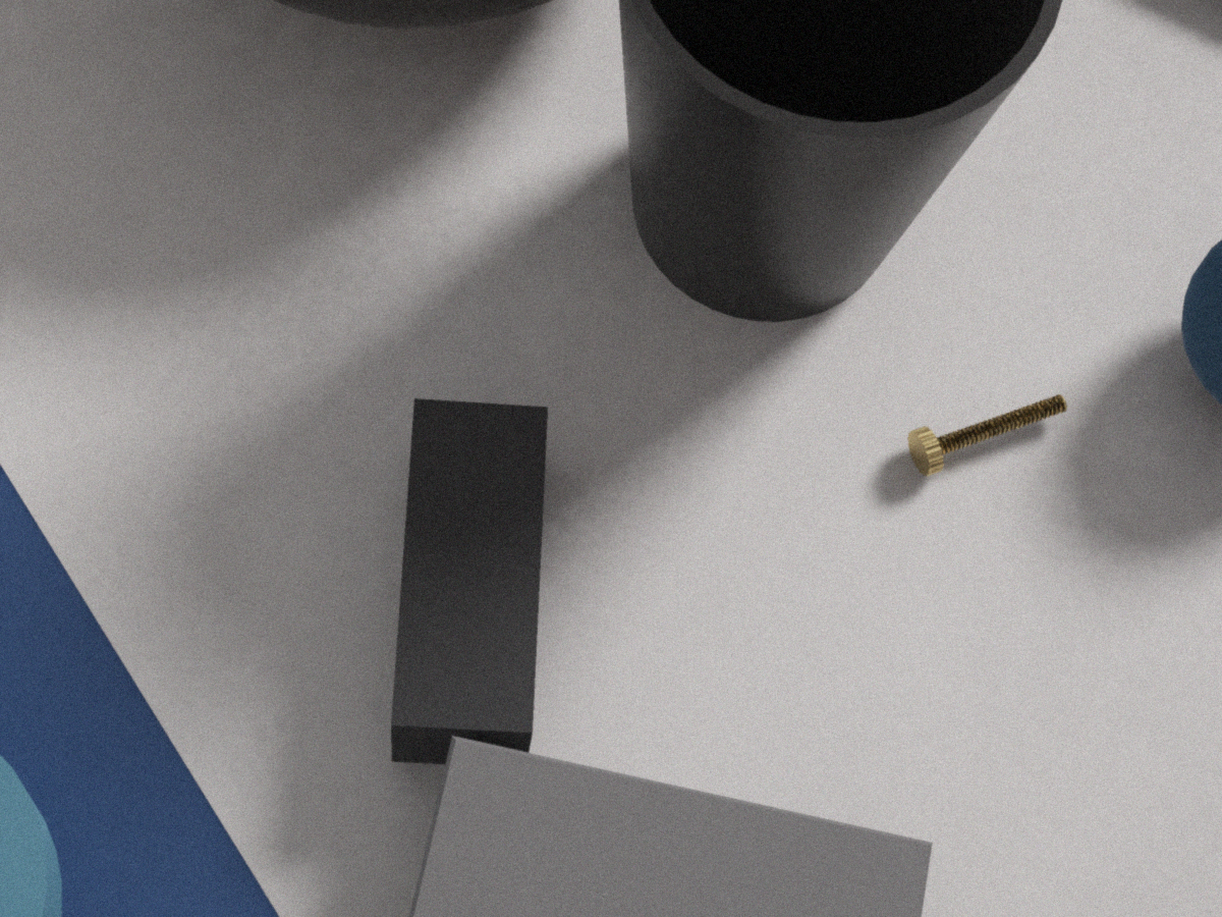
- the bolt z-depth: 45.6 cm.
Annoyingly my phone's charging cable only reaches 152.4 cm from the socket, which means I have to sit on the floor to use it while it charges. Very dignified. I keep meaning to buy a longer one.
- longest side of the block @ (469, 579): 6.4 cm.
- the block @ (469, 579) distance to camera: 42.1 cm.
